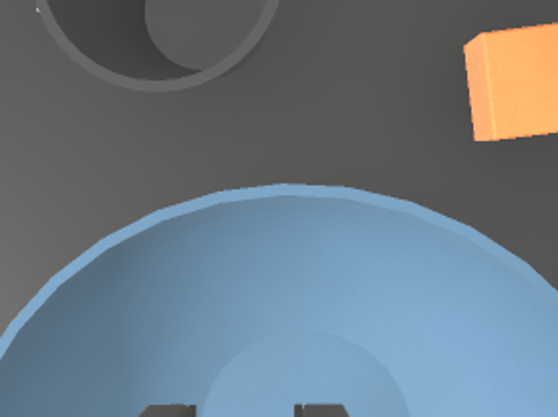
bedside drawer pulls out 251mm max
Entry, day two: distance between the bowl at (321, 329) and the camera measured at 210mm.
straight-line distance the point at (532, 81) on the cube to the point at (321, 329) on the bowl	83mm
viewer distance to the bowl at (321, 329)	210mm
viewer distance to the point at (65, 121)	213mm
